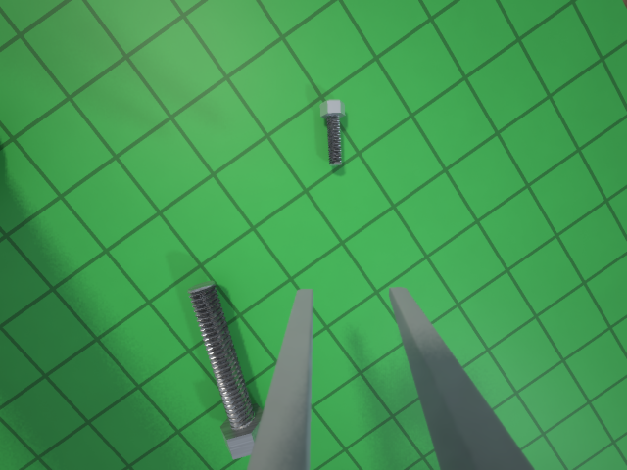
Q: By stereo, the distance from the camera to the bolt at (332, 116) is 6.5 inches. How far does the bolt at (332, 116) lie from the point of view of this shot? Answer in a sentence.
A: Measured from the camera, the bolt at (332, 116) is 6.5 inches away.
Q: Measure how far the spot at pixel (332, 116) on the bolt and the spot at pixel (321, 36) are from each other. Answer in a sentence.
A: Measured point to point, the spot at pixel (332, 116) on the bolt and the spot at pixel (321, 36) are 1.9 inches apart.
